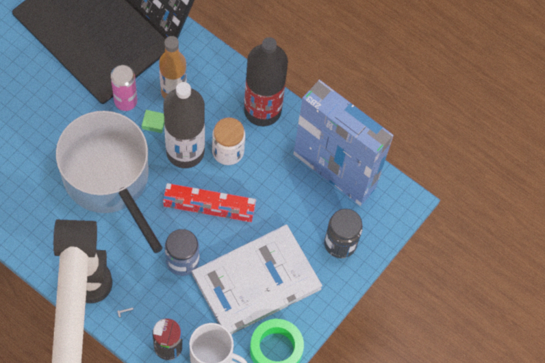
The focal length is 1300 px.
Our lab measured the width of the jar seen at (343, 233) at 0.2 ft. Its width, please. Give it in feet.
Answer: 0.2 ft
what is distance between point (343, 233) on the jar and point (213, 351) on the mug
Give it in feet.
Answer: about 1.1 ft
